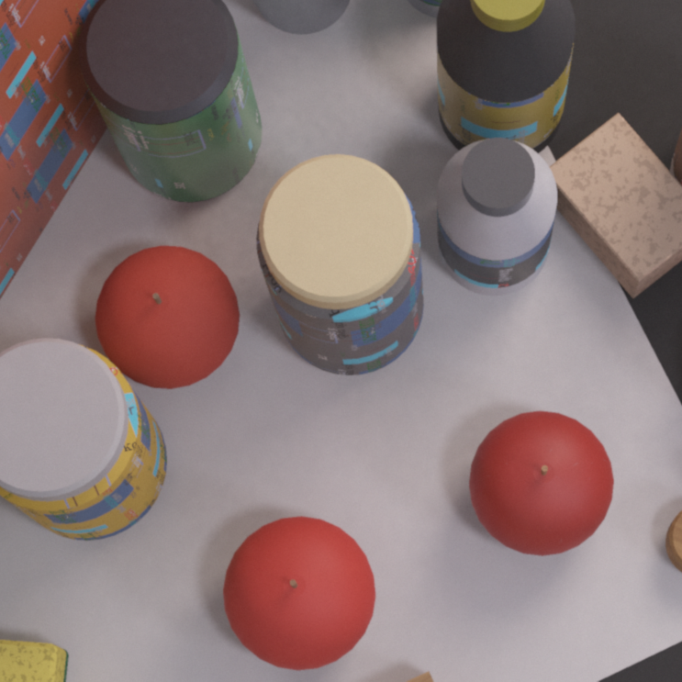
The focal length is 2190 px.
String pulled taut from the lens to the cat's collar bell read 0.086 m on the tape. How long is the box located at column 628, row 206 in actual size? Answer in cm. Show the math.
Distance: about 96.4 cm
Edge pixels: (576, 146), (676, 263)
Size in pixels = sqrt((676 - 576)^2 + (263 - 146)^2) = 154 px
Real size = distance * size in pixels / focal length = 96.4 * 154 / 2190 = 6.8 cm
